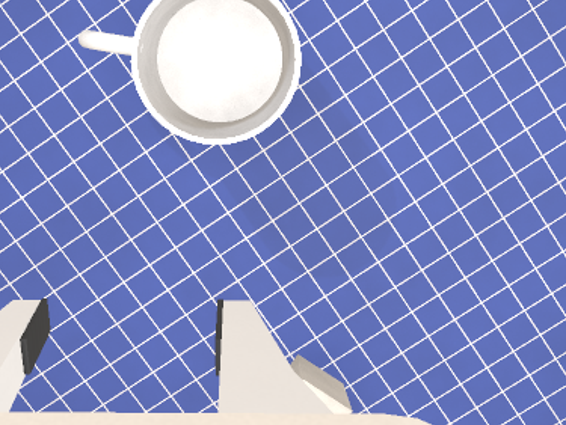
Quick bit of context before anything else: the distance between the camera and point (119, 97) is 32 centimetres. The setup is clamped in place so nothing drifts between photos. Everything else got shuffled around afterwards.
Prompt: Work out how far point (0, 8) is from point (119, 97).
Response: 7.2 centimetres

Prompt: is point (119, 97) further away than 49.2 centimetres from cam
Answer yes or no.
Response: no

